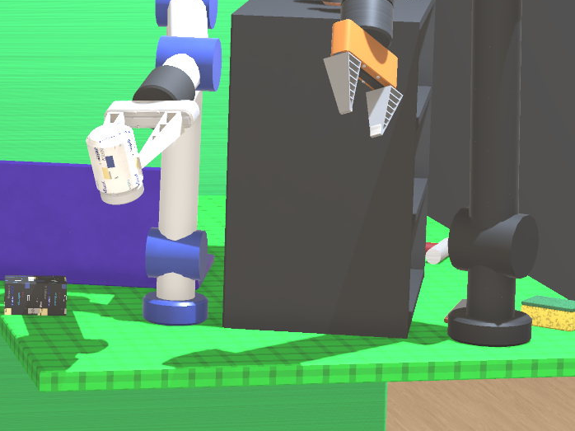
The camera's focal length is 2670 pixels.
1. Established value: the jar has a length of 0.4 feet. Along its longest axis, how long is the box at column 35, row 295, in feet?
0.4
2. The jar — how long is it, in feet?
0.4
